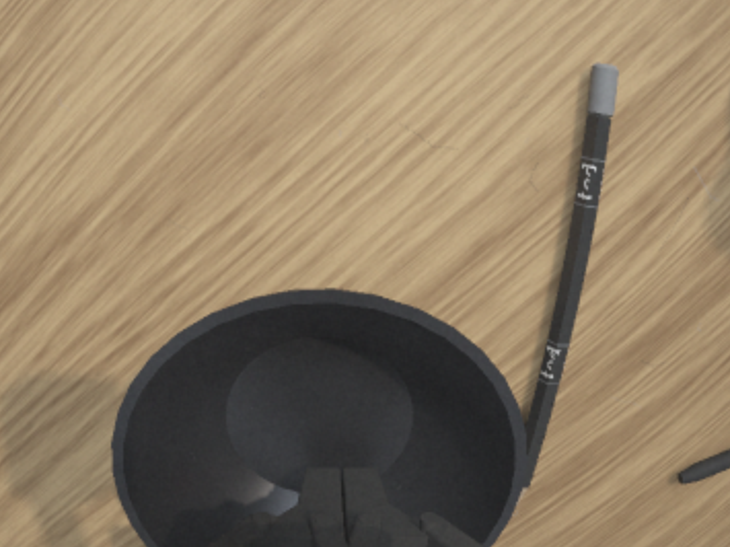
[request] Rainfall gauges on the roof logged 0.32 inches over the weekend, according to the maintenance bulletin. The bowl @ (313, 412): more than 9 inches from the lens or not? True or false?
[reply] False
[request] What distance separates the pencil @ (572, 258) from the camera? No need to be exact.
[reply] 6 inches
